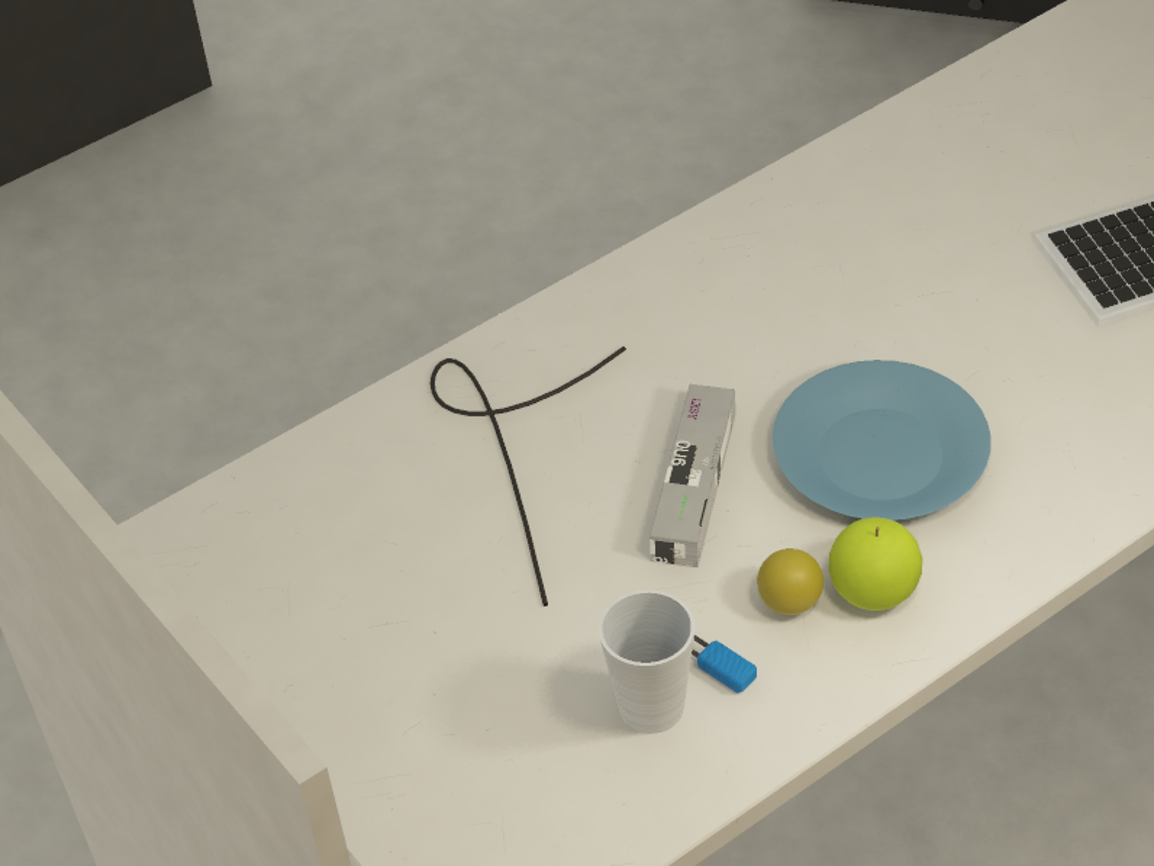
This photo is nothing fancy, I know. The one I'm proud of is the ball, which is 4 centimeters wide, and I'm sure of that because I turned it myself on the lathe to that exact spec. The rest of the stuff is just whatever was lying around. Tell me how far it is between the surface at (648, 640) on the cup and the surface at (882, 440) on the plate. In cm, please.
25 centimeters
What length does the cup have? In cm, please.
9 centimeters
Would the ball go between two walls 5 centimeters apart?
yep
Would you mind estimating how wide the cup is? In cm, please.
5 centimeters
